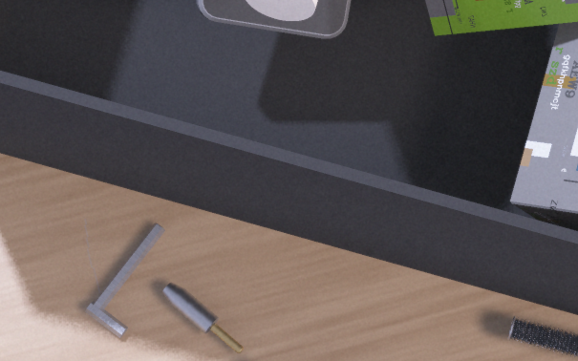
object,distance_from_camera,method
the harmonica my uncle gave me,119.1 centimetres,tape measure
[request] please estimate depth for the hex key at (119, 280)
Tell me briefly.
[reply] Along the camera's viewing axis, the hex key at (119, 280) is 121.6 centimetres out.
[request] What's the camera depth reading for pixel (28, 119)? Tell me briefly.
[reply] Relative to the camera, pixel (28, 119) sits at a depth of 113 centimetres.
